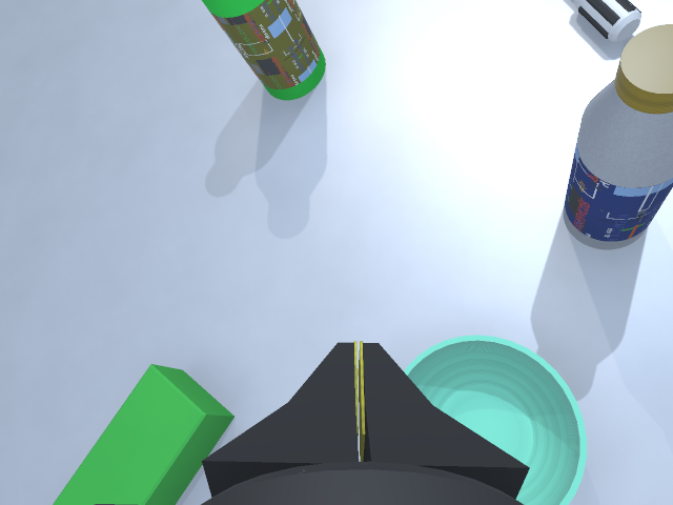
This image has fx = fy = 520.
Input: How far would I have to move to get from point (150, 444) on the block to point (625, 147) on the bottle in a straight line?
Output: 30.7 cm
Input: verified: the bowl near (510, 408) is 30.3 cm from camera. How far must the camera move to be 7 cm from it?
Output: 23.3 cm
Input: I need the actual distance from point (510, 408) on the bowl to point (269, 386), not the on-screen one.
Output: 15.8 cm
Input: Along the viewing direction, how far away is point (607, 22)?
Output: 34.6 cm
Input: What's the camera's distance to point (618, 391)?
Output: 29.2 cm
